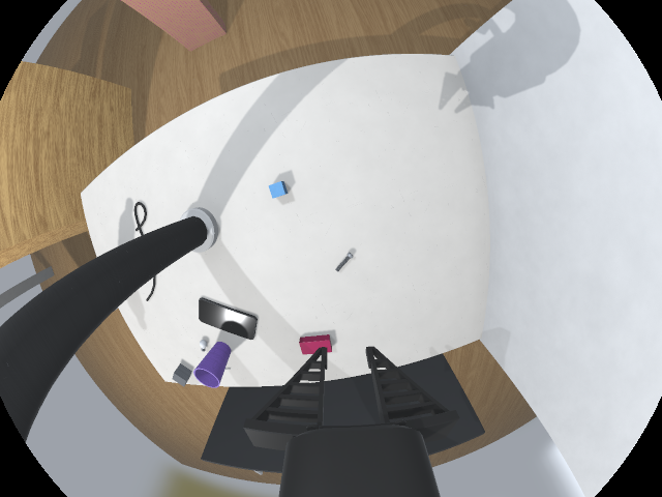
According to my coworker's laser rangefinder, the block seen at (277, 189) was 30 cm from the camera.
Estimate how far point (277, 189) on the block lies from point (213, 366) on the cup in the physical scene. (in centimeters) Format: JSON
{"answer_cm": 32.8}
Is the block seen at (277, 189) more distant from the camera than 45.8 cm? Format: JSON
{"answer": false}
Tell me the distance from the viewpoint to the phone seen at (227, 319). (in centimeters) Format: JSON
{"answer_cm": 37.8}
